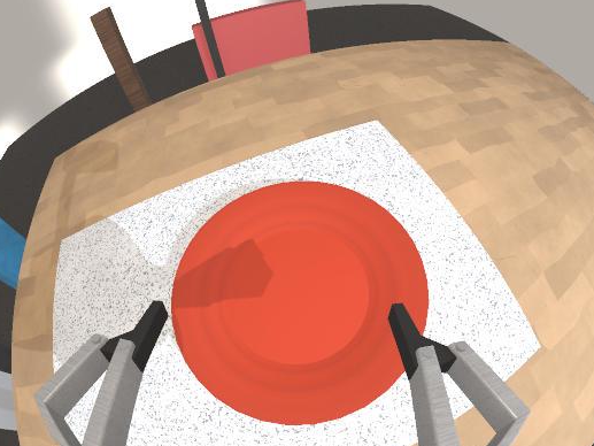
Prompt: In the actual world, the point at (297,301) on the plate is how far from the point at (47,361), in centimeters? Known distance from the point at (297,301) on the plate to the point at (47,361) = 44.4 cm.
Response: 44.4 cm

